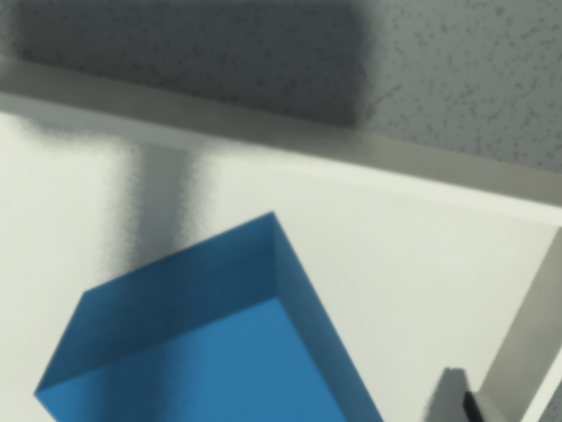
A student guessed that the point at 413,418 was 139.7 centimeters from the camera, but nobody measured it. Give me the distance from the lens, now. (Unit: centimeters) About 14.3 centimeters from the camera.
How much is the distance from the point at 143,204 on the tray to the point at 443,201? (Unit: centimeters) Roughly 5.8 centimeters in a straight line.
